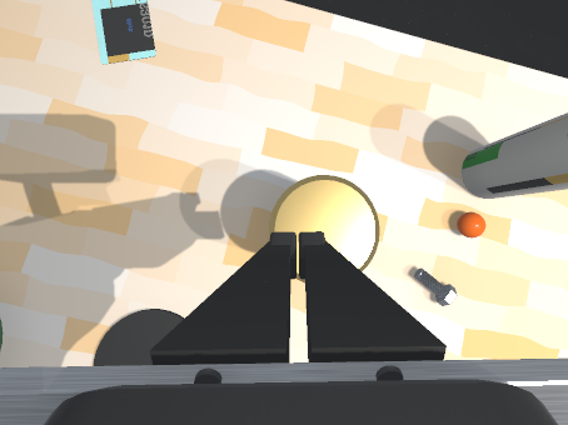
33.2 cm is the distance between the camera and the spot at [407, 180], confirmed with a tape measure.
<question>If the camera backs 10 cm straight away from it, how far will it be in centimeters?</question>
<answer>Going by the figure you gave, it's 43.2 cm.</answer>
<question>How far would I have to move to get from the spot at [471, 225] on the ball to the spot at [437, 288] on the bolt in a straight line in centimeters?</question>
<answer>It comes to 6.8 cm.</answer>
